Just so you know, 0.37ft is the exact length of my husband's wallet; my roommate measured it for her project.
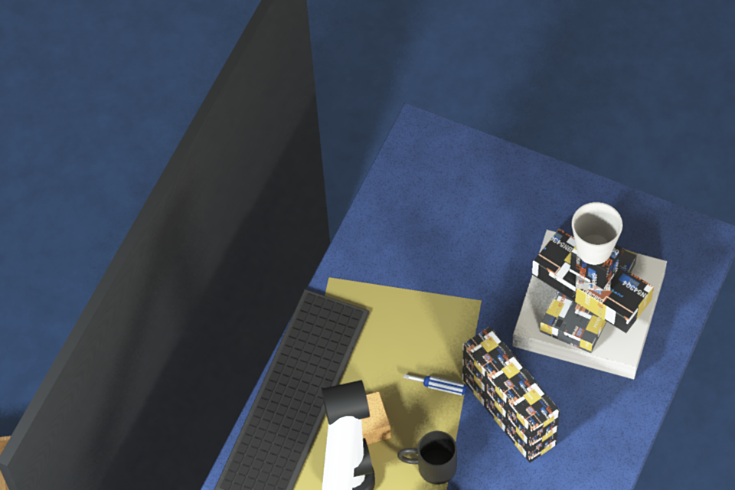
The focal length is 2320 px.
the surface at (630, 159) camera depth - 17.7ft
